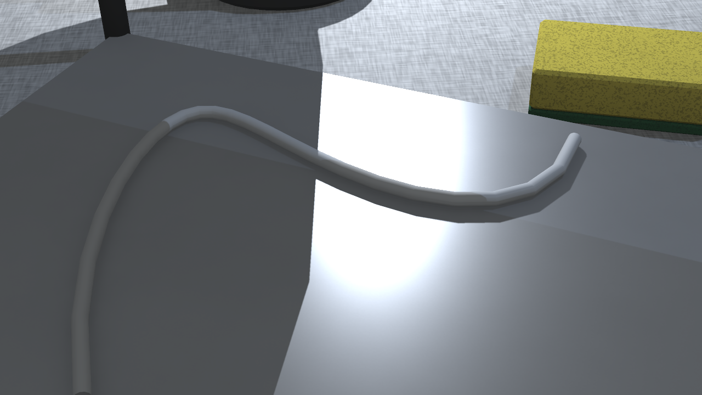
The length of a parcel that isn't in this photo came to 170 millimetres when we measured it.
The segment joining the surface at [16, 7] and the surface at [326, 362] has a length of 412 millimetres.
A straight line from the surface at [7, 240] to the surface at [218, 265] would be 98 millimetres long.
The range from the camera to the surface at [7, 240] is 445 millimetres.
